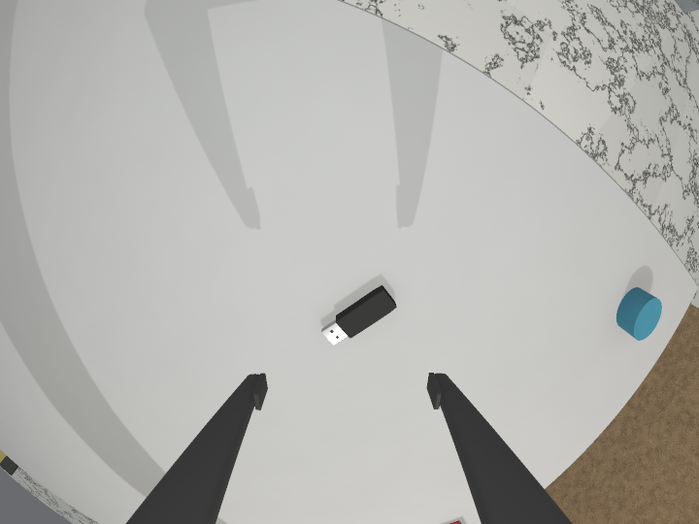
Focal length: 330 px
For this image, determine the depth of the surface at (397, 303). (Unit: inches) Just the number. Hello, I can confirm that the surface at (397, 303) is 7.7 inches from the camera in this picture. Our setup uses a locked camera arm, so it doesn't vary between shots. 7.7
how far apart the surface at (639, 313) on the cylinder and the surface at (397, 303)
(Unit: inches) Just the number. 7.7
